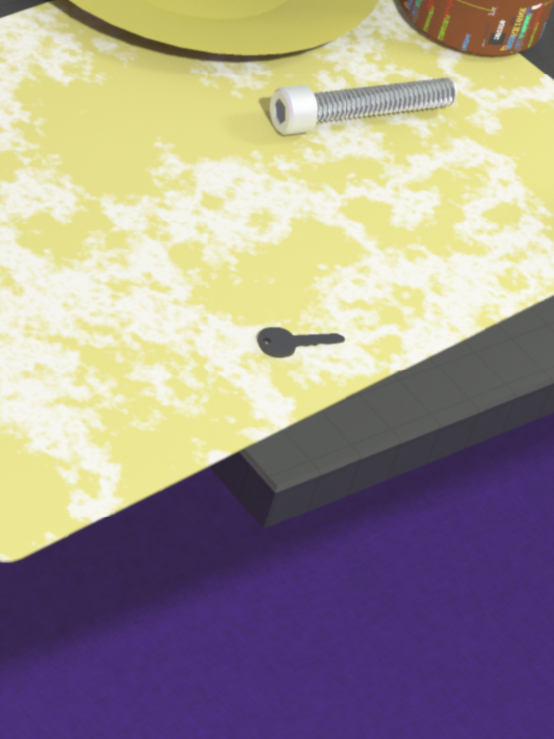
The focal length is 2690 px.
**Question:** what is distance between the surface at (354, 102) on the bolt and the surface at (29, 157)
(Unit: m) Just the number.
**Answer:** 0.18

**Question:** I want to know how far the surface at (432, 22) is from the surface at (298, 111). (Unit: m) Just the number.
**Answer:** 0.14

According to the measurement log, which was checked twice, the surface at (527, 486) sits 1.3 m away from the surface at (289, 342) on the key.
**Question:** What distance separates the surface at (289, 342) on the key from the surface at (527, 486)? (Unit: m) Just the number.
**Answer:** 1.3

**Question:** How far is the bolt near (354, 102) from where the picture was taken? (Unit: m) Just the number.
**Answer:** 1.39

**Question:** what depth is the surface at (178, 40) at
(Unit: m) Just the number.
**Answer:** 1.4

